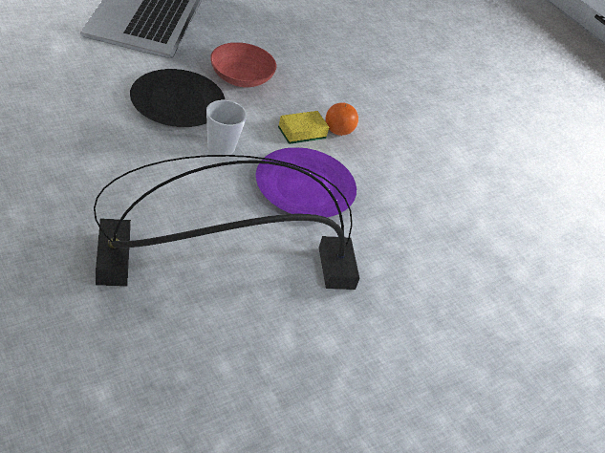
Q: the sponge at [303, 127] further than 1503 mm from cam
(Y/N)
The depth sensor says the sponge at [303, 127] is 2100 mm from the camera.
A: Y.
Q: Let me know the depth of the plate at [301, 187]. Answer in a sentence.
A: The range from the camera to the plate at [301, 187] is 1984 mm.
